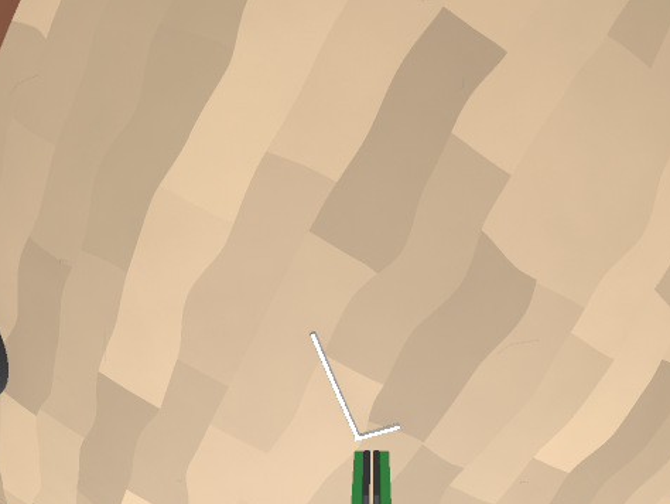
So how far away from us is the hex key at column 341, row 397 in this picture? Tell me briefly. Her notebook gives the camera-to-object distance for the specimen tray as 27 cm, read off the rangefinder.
It's about 23 cm away.
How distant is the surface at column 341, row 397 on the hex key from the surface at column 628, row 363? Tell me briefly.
About 17 cm.
